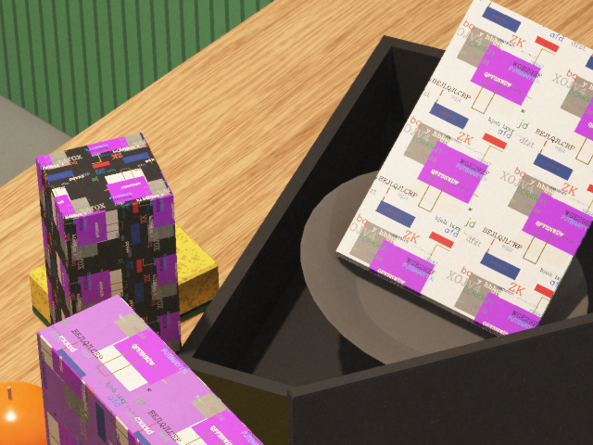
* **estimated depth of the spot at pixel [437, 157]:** 2.1 m
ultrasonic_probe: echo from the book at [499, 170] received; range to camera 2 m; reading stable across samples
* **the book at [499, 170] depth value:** 2 m
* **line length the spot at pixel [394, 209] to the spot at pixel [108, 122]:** 0.3 m
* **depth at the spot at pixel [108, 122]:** 2.2 m
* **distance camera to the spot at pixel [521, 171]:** 2 m
